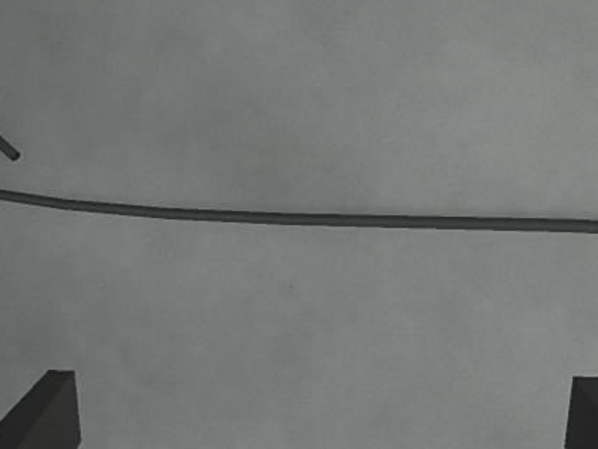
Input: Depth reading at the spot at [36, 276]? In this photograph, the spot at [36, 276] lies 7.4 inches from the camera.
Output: 7.4 inches.
